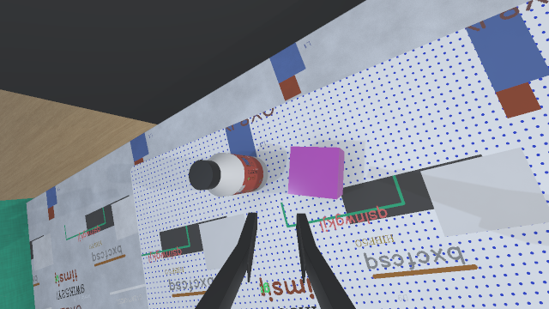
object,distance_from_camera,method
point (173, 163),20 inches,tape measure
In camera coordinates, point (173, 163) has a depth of 20 inches.
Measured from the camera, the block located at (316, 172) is 12 inches away.
